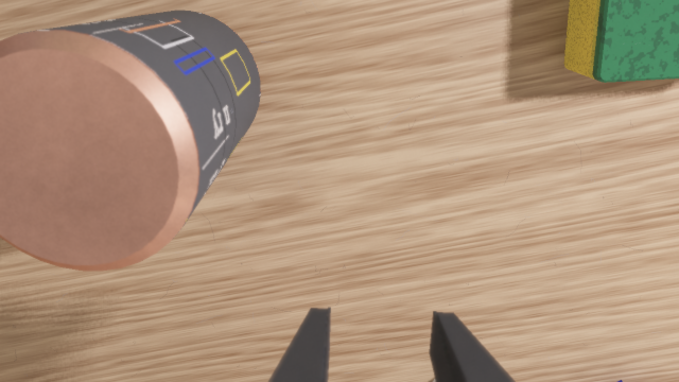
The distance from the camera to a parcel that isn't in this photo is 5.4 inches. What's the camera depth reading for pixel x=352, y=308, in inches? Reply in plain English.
Looks like 11.6 inches.

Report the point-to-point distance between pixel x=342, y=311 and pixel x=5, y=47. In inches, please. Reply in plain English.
Somewhere around 8.3 inches.

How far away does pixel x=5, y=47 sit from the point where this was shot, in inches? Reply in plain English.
It's 5.1 inches away.

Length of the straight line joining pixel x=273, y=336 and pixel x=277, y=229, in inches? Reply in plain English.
Roughly 2.6 inches.

